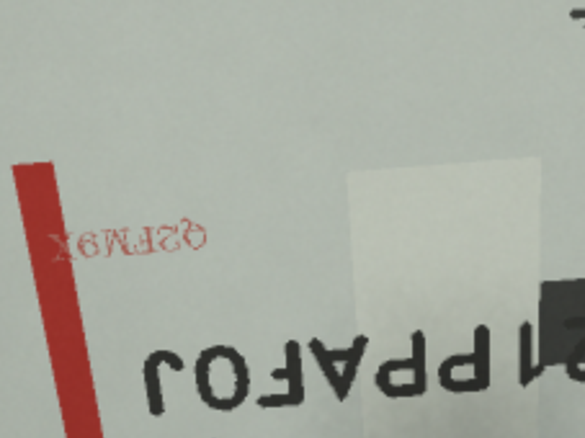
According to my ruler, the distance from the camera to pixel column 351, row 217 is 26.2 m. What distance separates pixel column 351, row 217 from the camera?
Roughly 26.2 cm. The 26.2 m figure must have the wrong number or unit.
